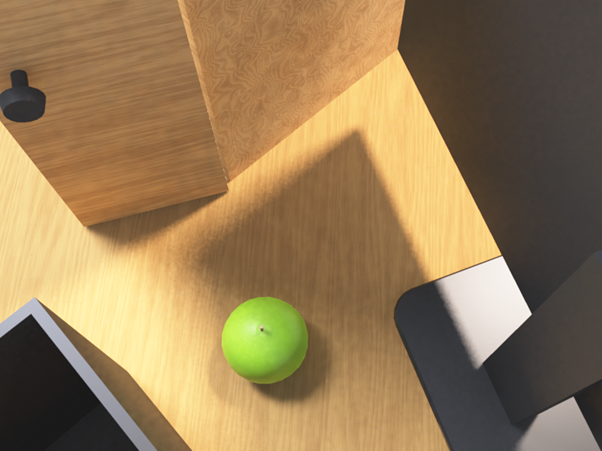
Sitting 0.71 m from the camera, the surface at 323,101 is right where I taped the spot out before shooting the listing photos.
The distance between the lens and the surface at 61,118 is 0.515 m.
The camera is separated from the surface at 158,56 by 0.481 m.
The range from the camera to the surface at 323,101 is 0.71 m.
